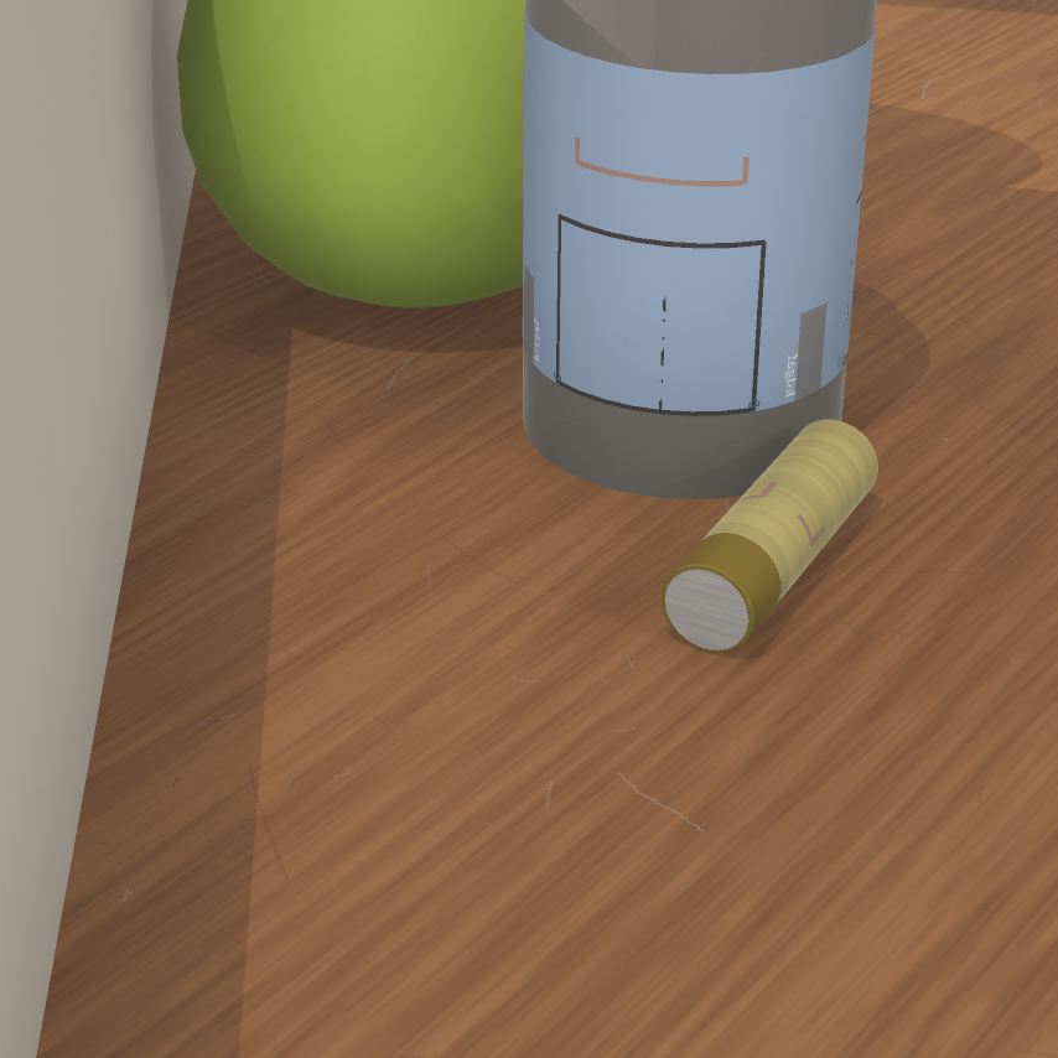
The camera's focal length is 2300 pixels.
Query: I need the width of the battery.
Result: 14 millimeters
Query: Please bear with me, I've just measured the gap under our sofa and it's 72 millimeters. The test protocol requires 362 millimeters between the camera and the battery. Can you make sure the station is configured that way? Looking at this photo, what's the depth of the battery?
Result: 330 millimeters
